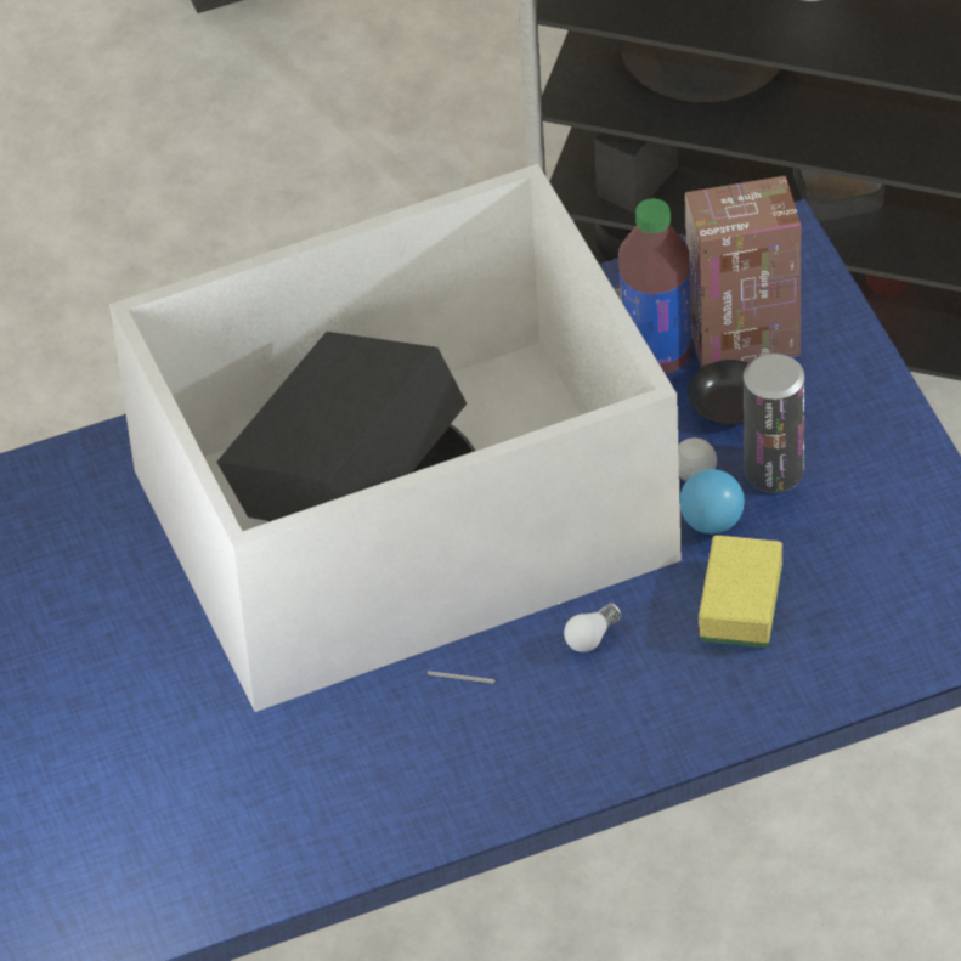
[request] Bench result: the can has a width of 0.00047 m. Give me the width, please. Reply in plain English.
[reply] 0.00047 m can't be right. It looks like about 0.05 m.
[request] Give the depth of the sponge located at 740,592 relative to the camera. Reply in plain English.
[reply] Around 4.29 m.
